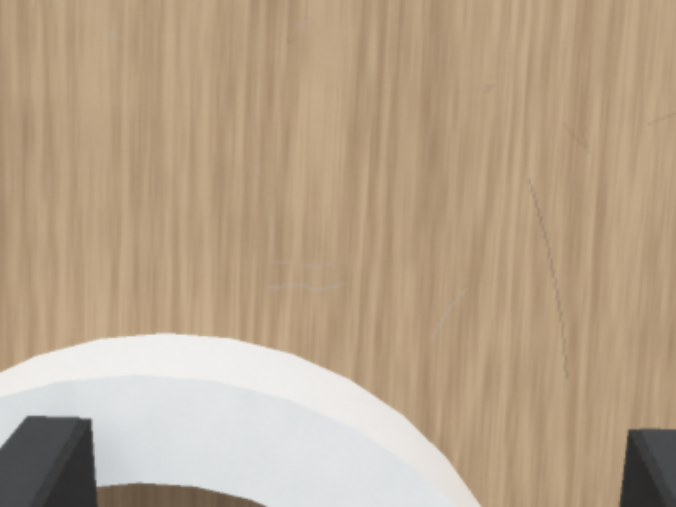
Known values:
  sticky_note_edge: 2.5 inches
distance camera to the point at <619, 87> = 5.7 inches.
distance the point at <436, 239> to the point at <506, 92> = 0.9 inches.
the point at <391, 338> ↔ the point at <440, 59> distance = 1.5 inches.
